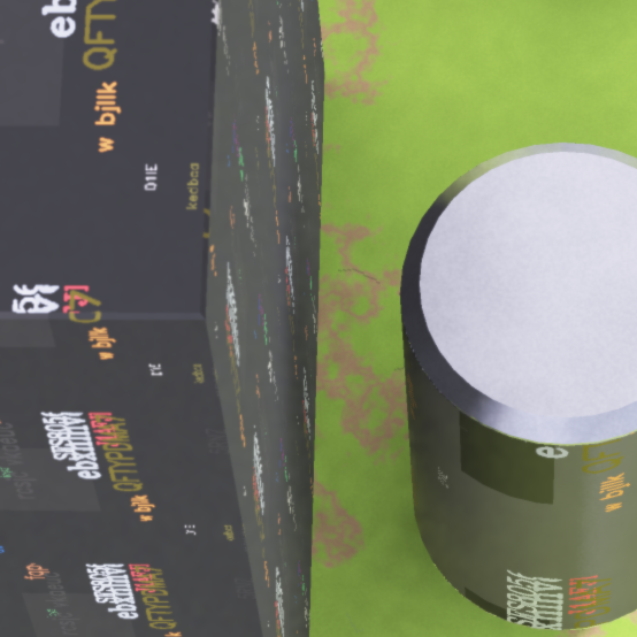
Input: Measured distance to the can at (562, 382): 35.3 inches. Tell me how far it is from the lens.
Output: 35.3 inches.
